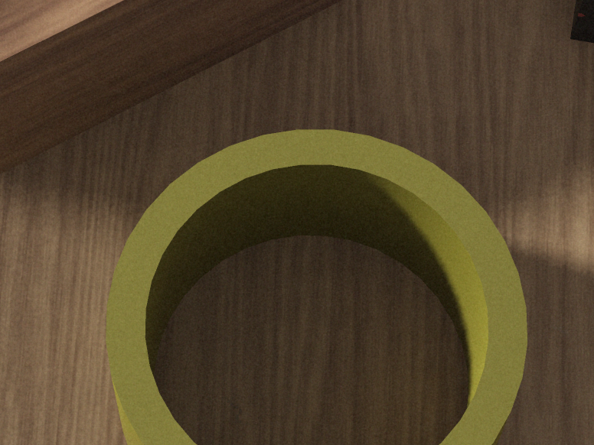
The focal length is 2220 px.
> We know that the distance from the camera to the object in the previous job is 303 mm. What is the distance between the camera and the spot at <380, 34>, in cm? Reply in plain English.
The spot at <380, 34> has a depth from the camera of 56.7 centimetres.
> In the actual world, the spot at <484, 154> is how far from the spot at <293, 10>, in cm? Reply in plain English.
The vector from the spot at <484, 154> to the spot at <293, 10> has a length of 6 centimetres.
